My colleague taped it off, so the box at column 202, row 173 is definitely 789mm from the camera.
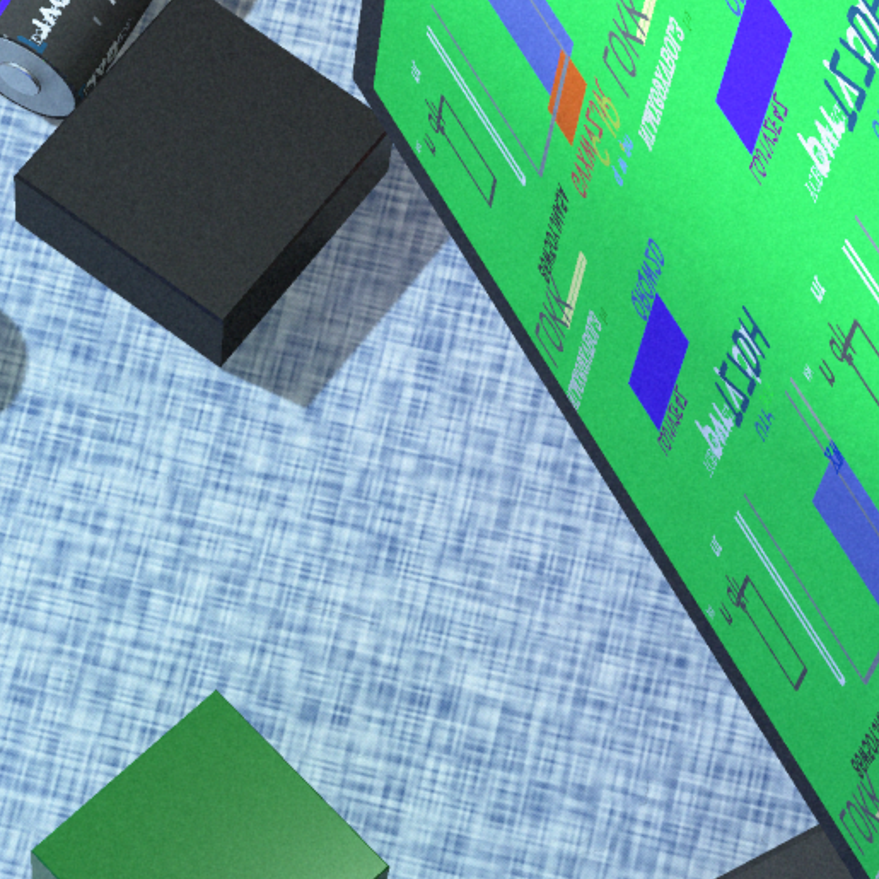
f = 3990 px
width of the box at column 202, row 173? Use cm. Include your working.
Distance ~ 78.9 cm (your figure)
Endpoints: (97, 83), (308, 262)
Size in the image = sqrt((308 - 97)**2 + (262 - 83)**2) = 277 px
True size = distance * size in the image / focal length = 78.9 * 277 / 3990 = 5.5 cm
